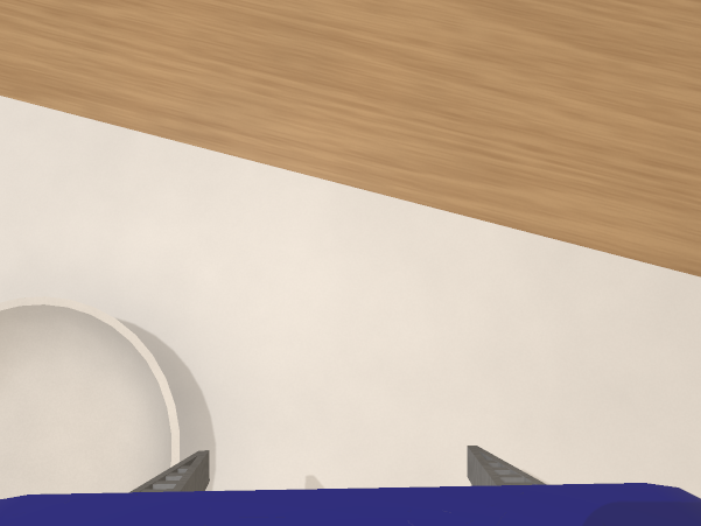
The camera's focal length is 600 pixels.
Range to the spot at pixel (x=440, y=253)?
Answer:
24cm.
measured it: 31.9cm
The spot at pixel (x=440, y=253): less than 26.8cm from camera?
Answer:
No.
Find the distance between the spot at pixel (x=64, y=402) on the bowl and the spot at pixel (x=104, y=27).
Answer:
21.9cm.
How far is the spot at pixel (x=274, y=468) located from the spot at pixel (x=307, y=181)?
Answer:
15.1cm.
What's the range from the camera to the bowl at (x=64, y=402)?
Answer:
31.1cm.
